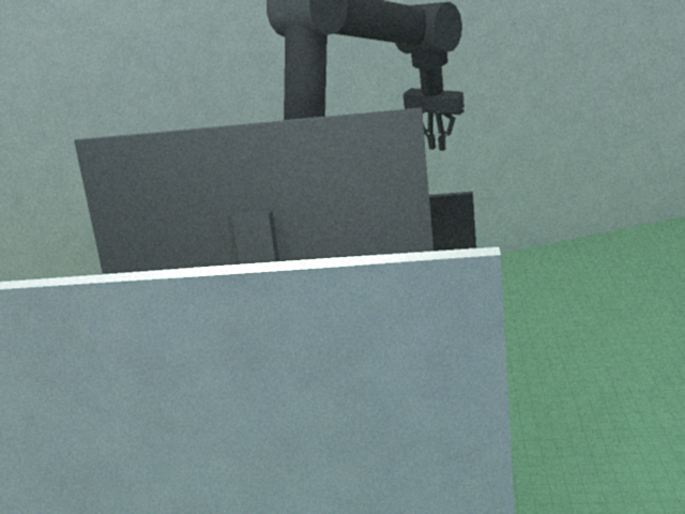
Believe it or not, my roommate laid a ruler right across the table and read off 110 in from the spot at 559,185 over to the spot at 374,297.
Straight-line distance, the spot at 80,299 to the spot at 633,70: 116.9 in.
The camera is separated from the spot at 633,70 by 123.8 in.
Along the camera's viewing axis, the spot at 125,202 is 37.3 in out.
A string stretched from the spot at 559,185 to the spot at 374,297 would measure 110 in.
